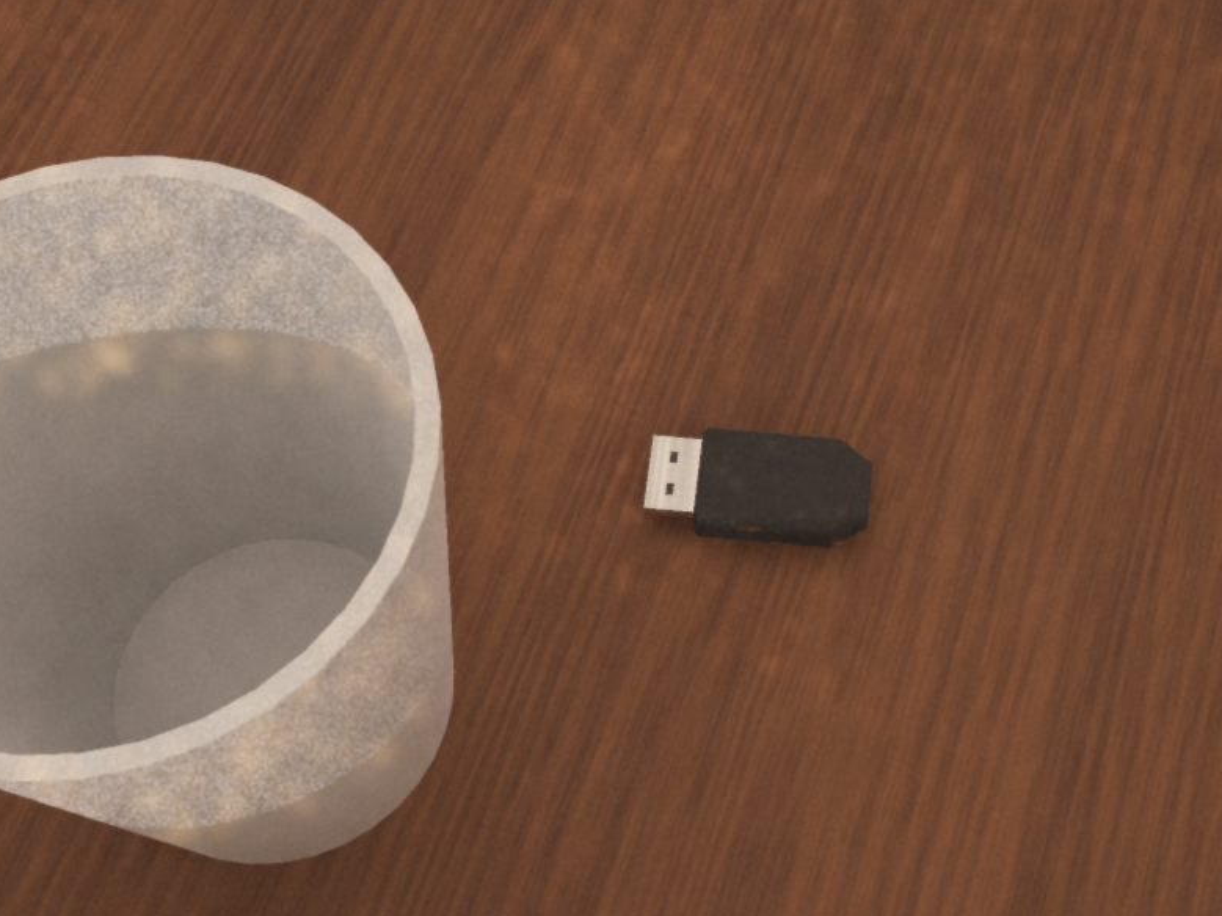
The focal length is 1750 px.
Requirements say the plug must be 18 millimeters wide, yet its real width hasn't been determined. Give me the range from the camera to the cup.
289 millimeters
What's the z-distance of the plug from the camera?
300 millimeters
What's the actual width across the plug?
19 millimeters
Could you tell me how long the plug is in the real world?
39 millimeters
